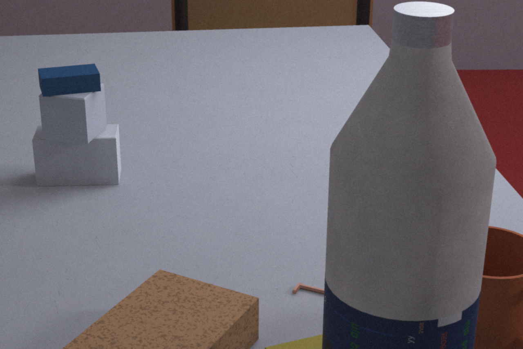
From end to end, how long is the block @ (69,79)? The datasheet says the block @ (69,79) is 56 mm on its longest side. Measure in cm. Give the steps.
Physical size = 5.6 cm (as stated)
There's nothing to calculate: the length is 5.6 cm.
